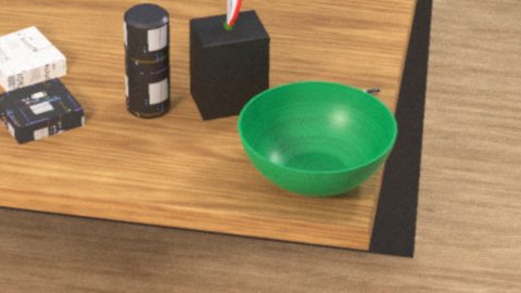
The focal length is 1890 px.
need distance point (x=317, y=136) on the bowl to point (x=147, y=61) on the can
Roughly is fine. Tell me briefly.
approx 22 cm
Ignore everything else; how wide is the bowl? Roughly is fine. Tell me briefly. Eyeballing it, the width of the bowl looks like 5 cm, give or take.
Something like 17 cm.
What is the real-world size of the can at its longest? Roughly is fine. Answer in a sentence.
It comes to about 14 cm.
